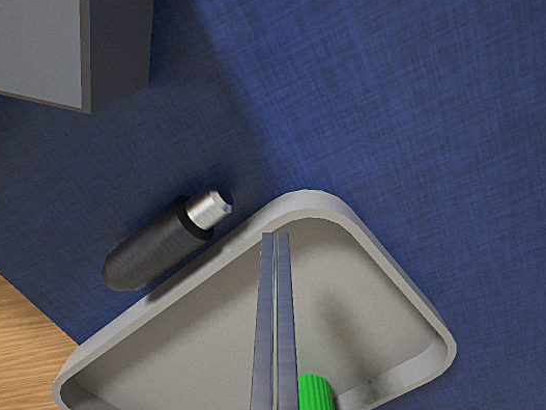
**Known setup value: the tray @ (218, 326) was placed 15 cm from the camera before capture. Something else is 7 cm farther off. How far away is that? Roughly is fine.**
22 cm

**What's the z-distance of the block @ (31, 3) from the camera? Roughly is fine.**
about 6 cm

